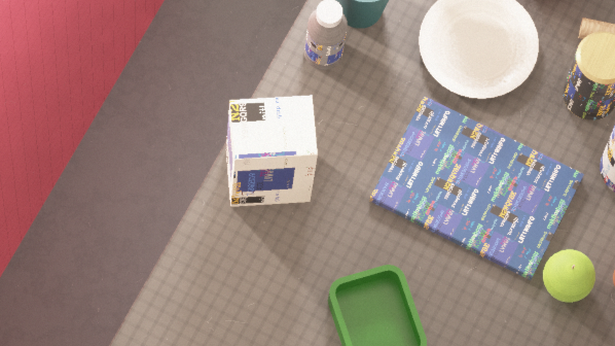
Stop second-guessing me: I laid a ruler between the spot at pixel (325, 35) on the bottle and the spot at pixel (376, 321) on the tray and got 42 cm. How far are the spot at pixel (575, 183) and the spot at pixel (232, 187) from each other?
51 cm.
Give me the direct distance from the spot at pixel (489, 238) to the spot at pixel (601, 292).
18 cm.
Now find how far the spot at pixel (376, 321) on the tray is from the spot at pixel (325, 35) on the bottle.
42 cm.
